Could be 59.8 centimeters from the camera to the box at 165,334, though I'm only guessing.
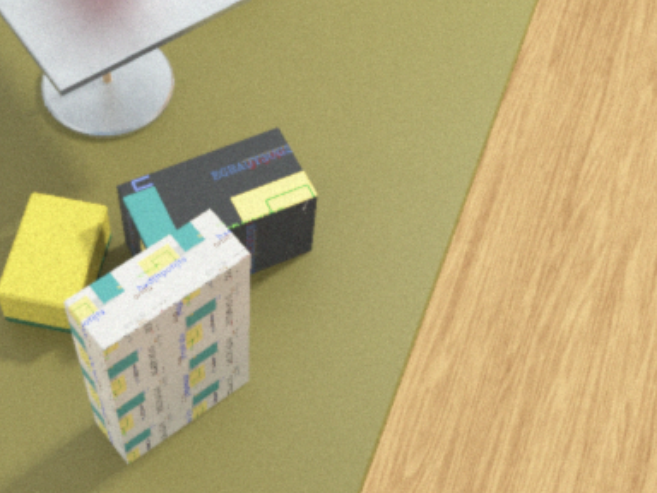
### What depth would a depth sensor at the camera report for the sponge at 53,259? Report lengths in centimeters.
About 82.5 centimeters

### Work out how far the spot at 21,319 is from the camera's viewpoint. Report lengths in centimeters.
About 83.5 centimeters

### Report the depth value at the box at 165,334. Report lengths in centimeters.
About 68.7 centimeters

